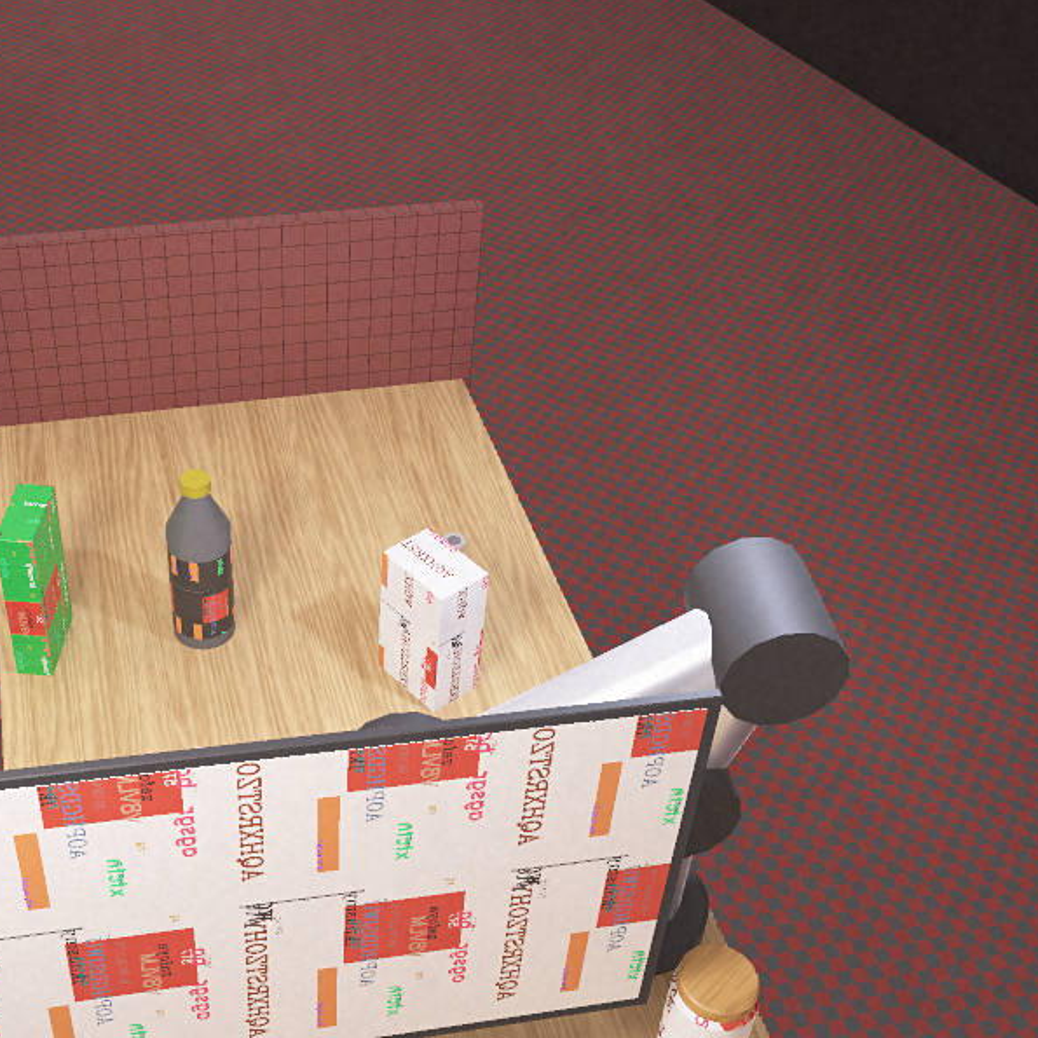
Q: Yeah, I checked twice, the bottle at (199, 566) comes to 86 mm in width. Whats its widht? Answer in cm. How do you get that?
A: Actual size ≈ 8.6 cm (your figure)
There's nothing to calculate: the width is 8.6 cm.
